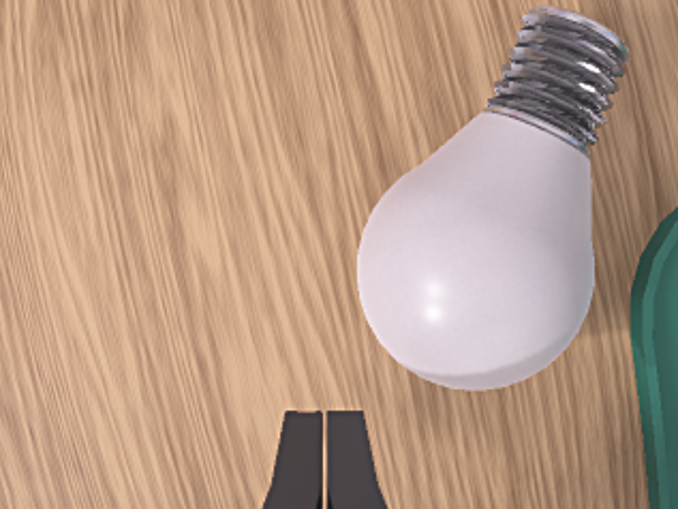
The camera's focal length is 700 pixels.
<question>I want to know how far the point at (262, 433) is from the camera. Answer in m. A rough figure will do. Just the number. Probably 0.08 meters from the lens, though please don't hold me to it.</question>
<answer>0.18</answer>
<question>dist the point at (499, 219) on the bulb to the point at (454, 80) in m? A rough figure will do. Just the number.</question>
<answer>0.06</answer>
